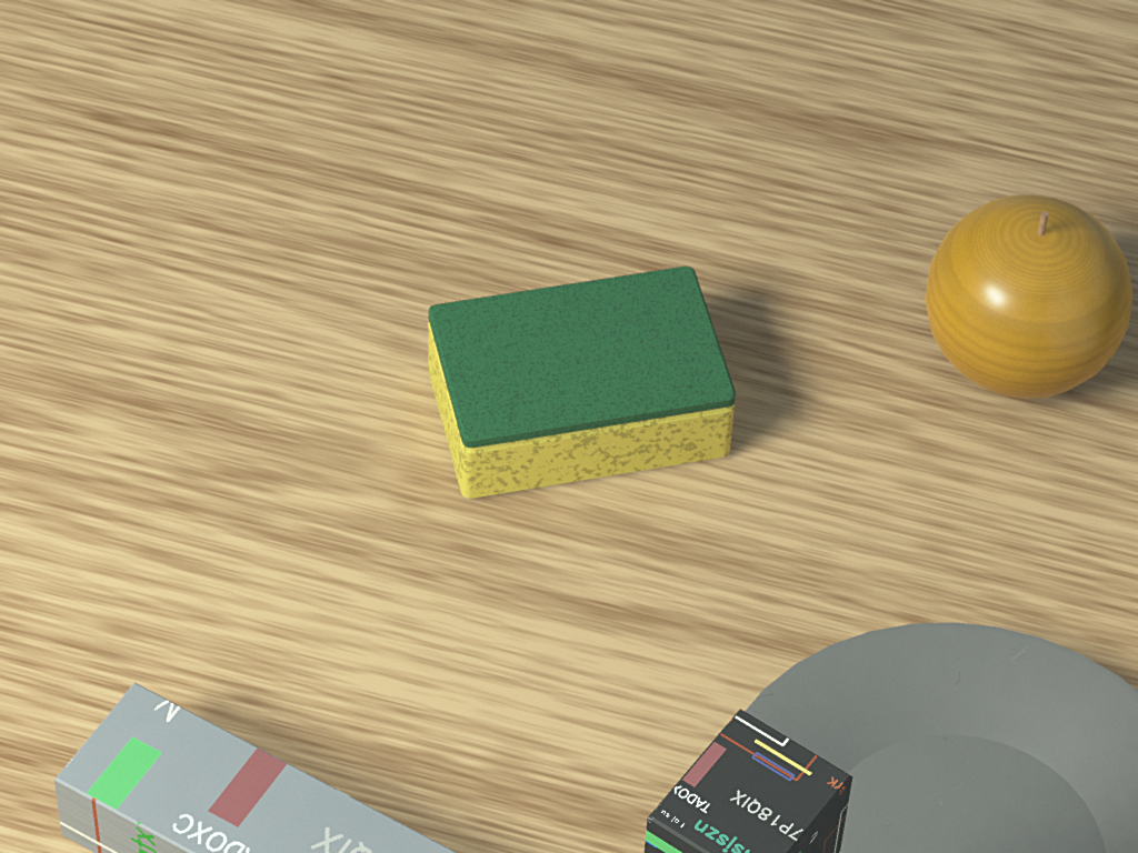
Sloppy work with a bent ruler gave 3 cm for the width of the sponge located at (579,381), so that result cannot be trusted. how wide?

It's about 7 cm across.

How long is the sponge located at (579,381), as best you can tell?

Maybe 10 cm.

